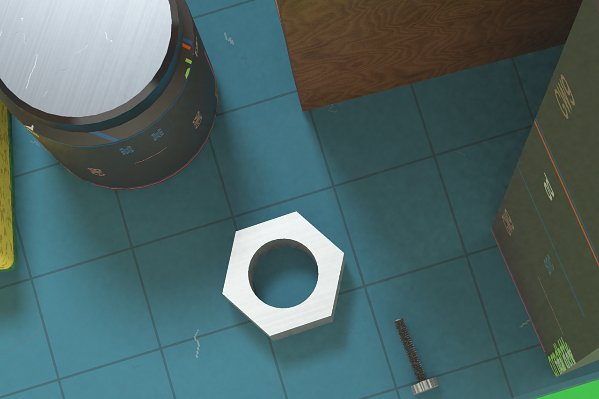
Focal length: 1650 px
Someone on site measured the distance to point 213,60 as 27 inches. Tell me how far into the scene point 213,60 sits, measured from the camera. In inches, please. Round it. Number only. 27
